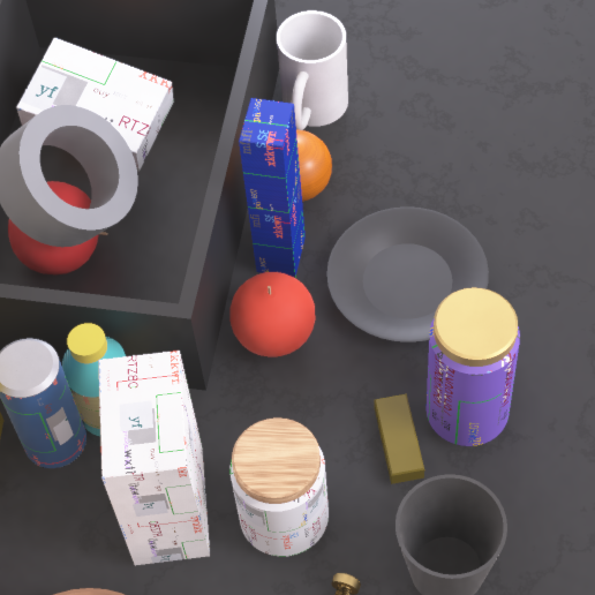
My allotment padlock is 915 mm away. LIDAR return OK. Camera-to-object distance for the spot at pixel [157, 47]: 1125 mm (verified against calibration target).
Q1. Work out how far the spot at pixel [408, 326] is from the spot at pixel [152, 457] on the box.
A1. Measured point to point, the spot at pixel [152, 457] on the box and the spot at pixel [408, 326] are 241 mm apart.

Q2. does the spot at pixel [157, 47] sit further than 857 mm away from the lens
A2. Yes.

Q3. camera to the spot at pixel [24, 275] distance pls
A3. The camera is separated from the spot at pixel [24, 275] by 1036 mm.

